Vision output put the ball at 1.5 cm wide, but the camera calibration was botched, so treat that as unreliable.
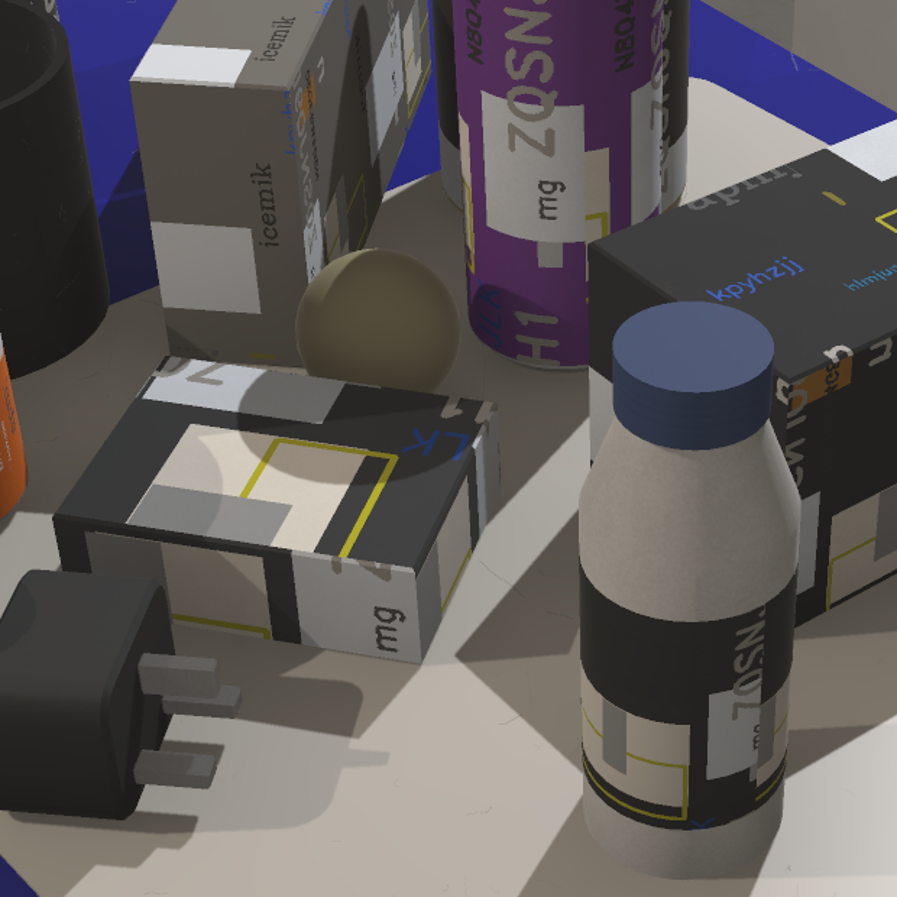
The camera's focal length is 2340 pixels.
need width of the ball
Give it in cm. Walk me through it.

Distance: about 59.9 cm
Endpoints: (298, 305), (460, 328)
Span in pixels = sqrt((460 - 298)^2 + (328 - 305)^2) = 164 px
Real span = distance * span in pixels / focal length = 59.9 * 164 / 2340 = 4.2 cm
